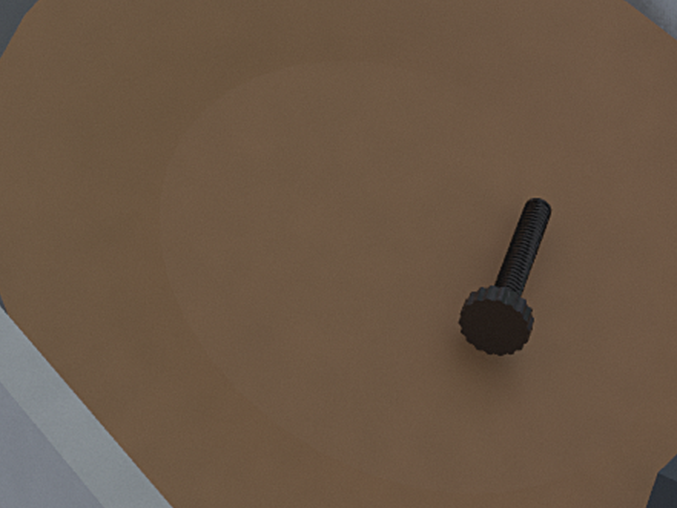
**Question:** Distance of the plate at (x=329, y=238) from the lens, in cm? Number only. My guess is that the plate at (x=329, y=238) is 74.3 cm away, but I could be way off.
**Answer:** 69.3

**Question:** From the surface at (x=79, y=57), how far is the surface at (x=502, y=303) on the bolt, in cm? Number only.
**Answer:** 13.2

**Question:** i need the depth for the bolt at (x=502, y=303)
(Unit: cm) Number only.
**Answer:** 67.3

